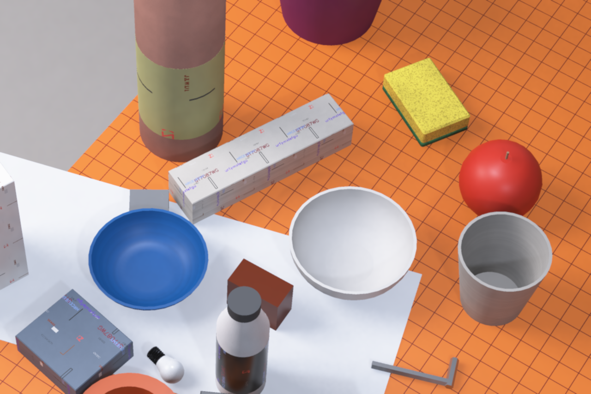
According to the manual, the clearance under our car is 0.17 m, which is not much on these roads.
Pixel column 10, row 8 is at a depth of 2.7 m.
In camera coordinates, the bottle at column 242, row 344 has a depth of 1.5 m.
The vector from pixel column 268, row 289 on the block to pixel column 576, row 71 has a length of 0.5 m.
